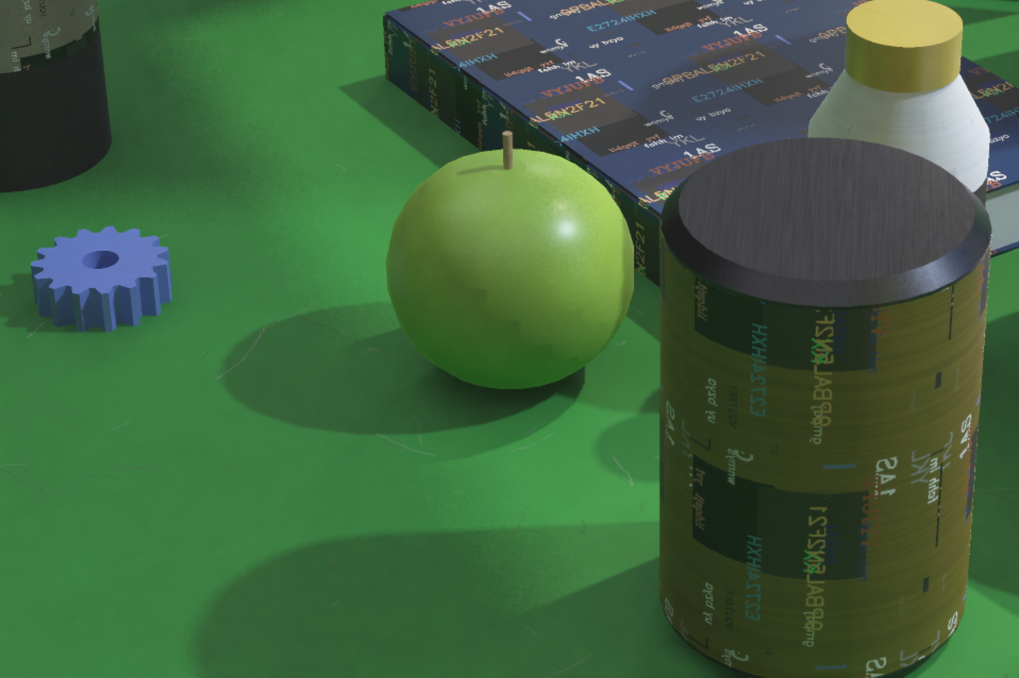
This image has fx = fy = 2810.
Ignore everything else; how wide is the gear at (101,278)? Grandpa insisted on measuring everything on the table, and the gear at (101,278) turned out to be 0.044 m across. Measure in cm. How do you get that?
True size ≈ 4.4 cm (your figure)
Answer: 4.4 cm
